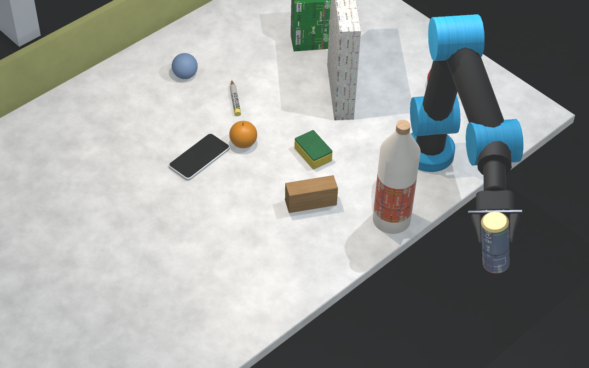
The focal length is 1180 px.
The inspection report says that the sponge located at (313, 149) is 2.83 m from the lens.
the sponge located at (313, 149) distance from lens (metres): 2.83
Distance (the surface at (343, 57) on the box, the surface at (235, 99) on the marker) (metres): 0.33
